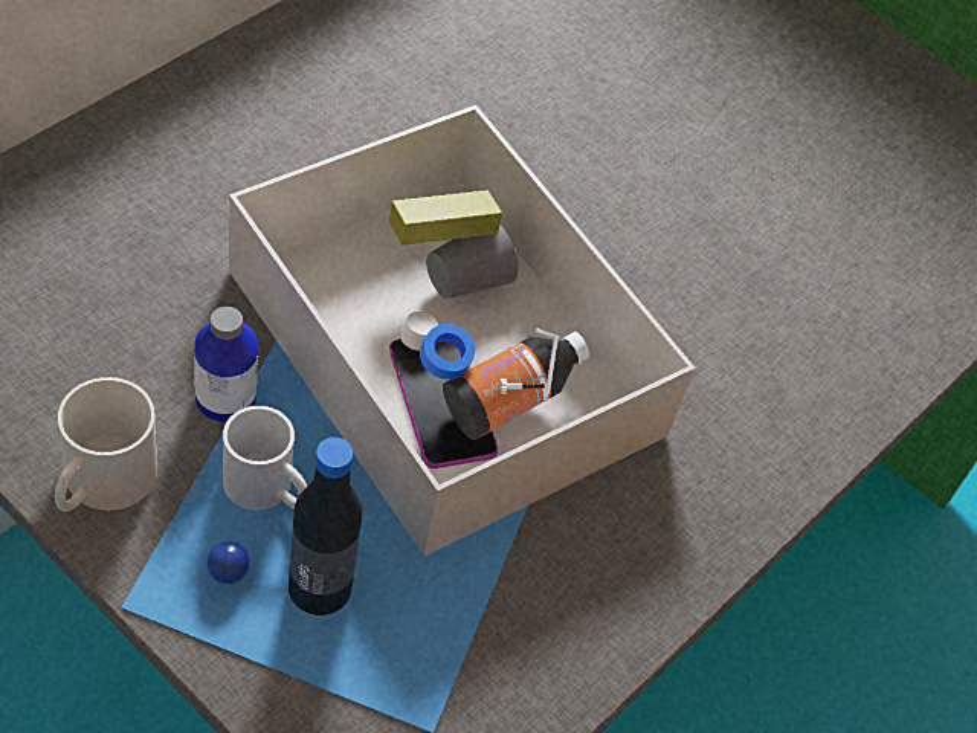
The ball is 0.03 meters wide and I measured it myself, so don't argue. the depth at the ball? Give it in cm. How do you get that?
Actual size = 3.0 cm (given)
Opposite edges: (208, 562), (249, 562)
Size in the image = 249 − 208 = 41 px
Focal length ≈ 1630 px
Distance from the camera = focal length × actual size / size in the image = 1630 × 3.0 / 41 = 119.3 cm
